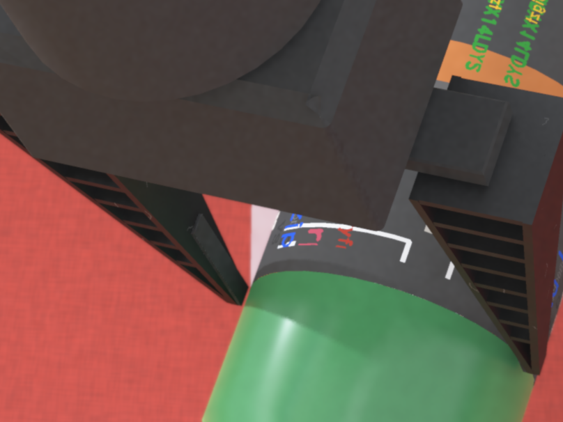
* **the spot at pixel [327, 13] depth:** 48.9 cm
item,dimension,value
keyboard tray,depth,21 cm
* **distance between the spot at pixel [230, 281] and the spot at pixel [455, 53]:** 8 cm
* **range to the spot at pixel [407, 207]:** 64.1 cm
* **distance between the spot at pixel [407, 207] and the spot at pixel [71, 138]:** 13.2 cm
